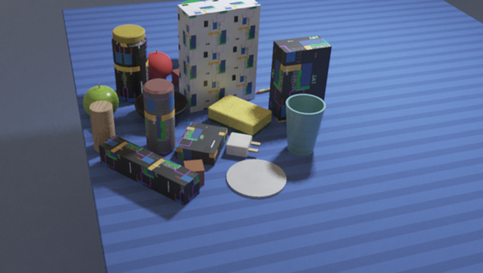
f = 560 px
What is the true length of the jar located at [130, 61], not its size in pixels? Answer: 16 centimetres
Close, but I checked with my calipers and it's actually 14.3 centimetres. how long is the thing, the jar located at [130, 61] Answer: 14.3 centimetres
